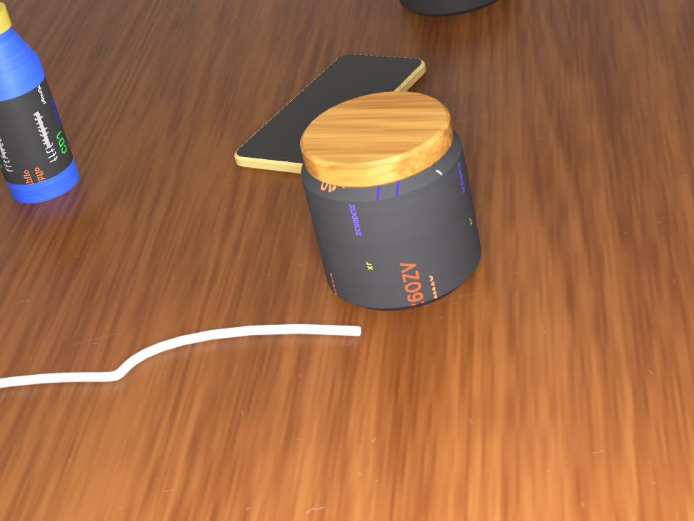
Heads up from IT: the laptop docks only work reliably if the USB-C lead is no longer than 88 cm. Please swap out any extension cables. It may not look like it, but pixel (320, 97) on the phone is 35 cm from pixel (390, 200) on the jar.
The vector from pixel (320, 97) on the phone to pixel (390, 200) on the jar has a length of 35 cm.
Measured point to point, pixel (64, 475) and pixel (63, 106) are 56 cm apart.
